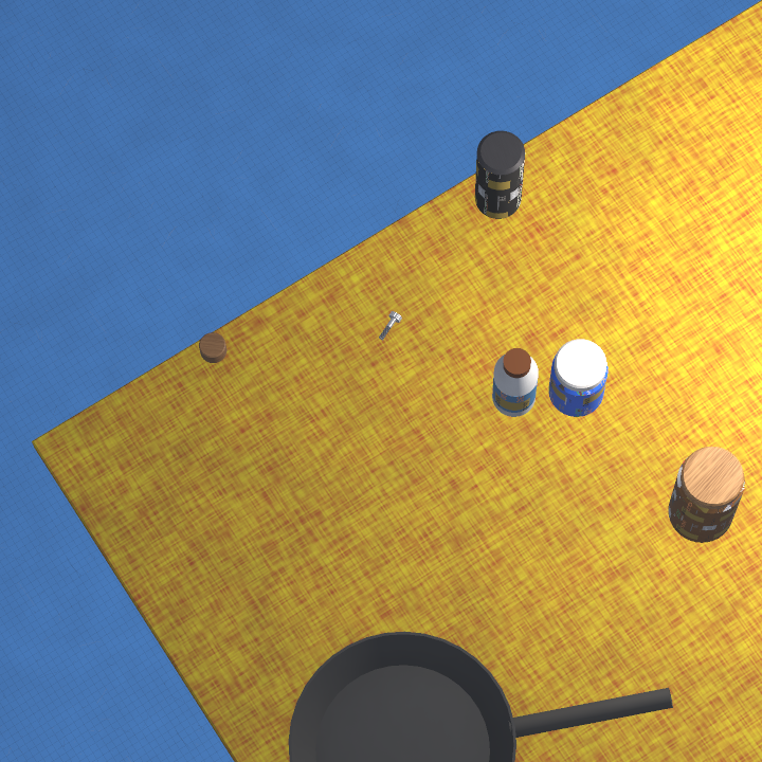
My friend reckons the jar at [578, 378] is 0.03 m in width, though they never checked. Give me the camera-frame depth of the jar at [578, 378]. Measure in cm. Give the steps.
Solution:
Actual size ~ 6.1 cm
Edges: (550, 374), (606, 382)
Apparent size = sqrt((606 - 550)**2 + (382 - 374)**2) = 57 px
Focal length ~ 2720 px
Distance = focal length * actual size / apparent size = 2720 * 6.1 / 57 = 291.1 cm
